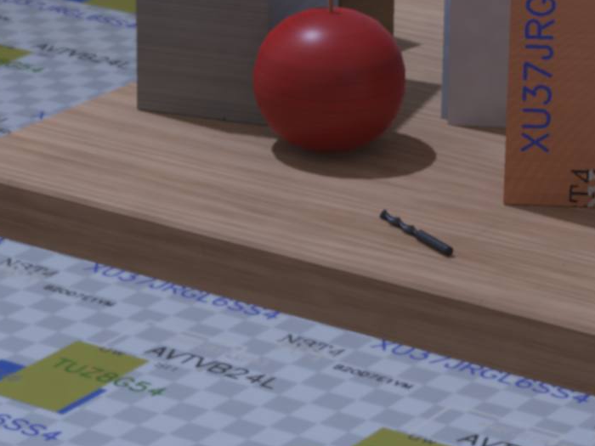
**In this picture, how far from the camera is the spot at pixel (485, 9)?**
around 1.5 m

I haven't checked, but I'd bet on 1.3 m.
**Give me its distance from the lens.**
around 1.5 m

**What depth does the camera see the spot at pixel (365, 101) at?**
around 1.4 m

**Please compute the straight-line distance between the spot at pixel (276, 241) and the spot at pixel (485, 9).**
around 0.2 m

